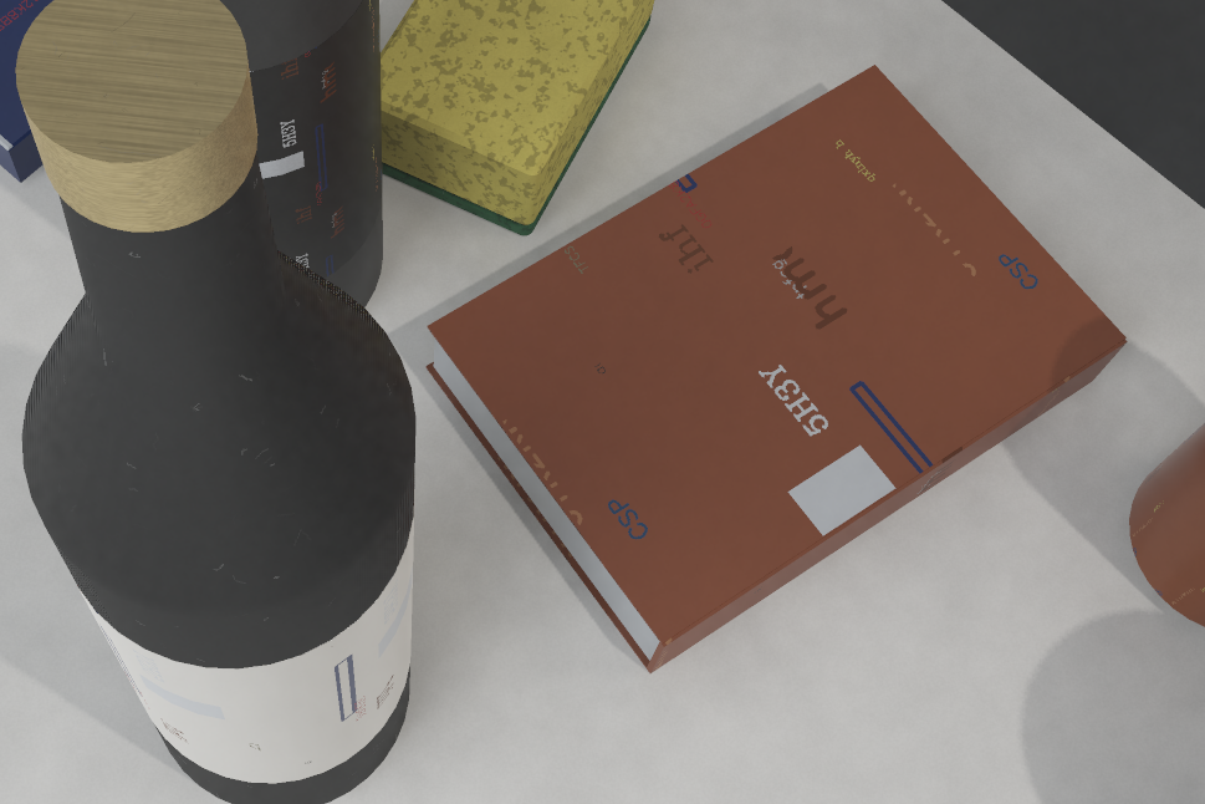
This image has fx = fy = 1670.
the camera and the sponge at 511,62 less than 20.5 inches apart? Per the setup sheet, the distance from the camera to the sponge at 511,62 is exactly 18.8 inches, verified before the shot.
yes
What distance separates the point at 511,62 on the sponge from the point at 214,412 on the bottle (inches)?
10.3
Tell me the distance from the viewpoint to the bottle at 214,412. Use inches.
9.6
